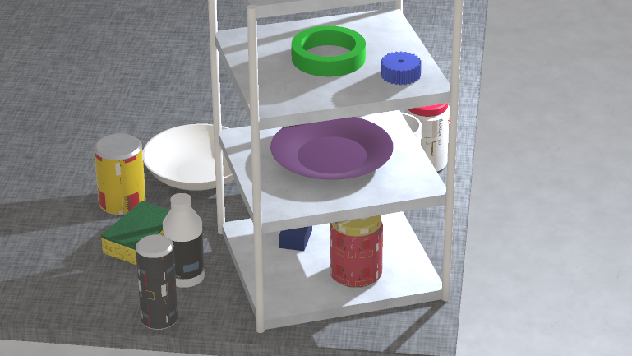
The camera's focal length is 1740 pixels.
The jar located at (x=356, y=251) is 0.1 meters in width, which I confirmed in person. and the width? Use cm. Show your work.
Actual size ≈ 10.0 cm, as given
No estimate is needed, so the answer is 10.0 cm.
